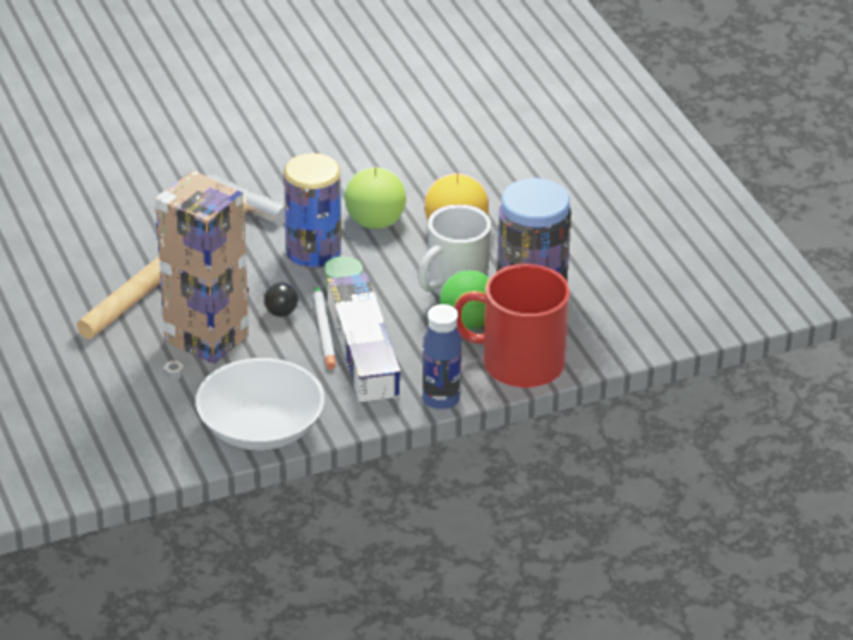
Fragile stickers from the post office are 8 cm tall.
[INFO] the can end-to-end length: 13 cm
